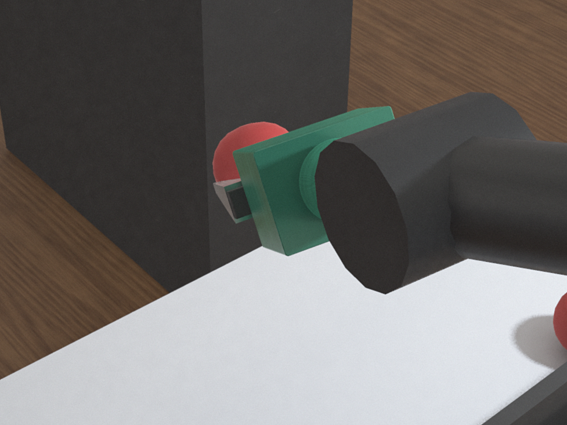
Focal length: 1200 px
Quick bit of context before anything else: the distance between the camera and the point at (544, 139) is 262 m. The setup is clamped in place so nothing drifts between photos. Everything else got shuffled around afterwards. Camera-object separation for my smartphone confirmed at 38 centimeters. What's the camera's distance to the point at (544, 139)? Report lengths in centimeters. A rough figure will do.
I think there's been a mix-up: it looks like 262 centimeters, not 262 m.

